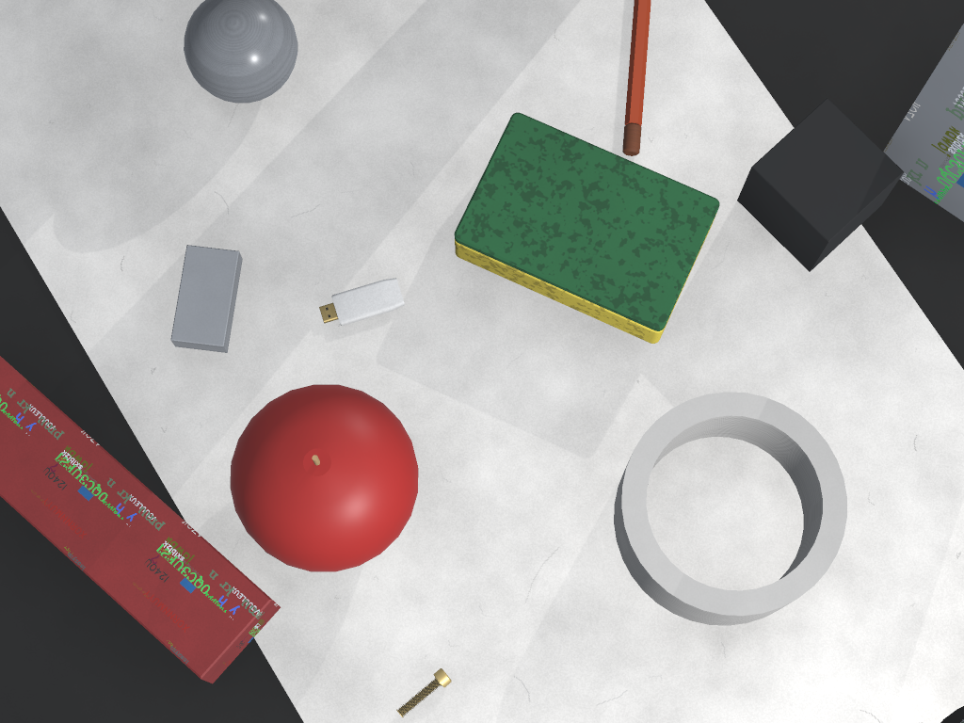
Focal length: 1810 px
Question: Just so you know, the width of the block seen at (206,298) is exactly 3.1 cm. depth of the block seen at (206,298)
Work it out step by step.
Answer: Physical size ≈ 3.1 cm, as given
Edges: (179, 294), (234, 303)
Size in pixels = √((234 - 179)² + (303 - 294)²) = 56 px
Distance from the camera = focal length · physical size / size in pixels = 1810 · 3.1 / 56 = 100.2 cm
